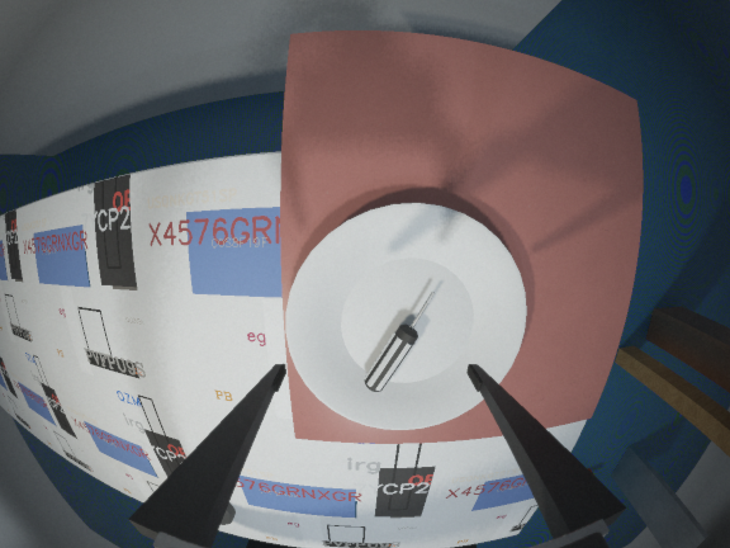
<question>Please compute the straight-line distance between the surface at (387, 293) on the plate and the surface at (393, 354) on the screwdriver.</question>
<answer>0.053 metres</answer>
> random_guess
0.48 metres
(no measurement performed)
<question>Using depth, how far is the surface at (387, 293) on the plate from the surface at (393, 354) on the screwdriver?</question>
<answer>0.053 metres</answer>
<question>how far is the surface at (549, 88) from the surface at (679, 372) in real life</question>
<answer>2.254 metres</answer>
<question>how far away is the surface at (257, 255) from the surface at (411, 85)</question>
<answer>0.204 metres</answer>
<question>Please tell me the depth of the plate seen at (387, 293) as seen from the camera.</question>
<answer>0.254 metres</answer>
